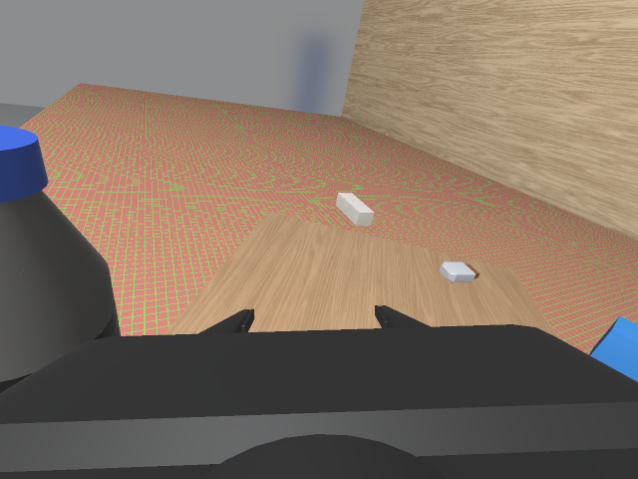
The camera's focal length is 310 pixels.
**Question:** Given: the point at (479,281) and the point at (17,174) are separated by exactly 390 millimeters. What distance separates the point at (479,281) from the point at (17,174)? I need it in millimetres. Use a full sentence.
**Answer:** A string stretched from the point at (479,281) to the point at (17,174) would measure 390 millimeters.

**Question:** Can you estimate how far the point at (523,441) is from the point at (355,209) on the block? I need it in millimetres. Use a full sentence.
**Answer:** Taking depth into account, the point at (355,209) on the block and the point at (523,441) are 402 millimeters apart.

